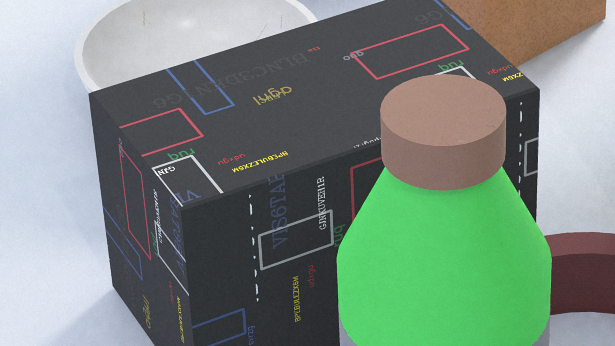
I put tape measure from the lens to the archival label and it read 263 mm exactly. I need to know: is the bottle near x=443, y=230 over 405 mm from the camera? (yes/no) yes
